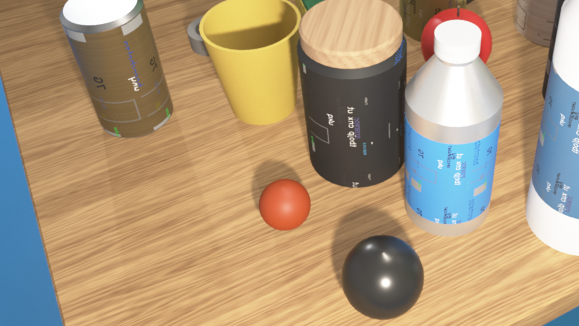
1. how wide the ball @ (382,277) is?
That'd be about 5.5cm.
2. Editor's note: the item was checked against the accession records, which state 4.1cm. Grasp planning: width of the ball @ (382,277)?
4.1cm wide.
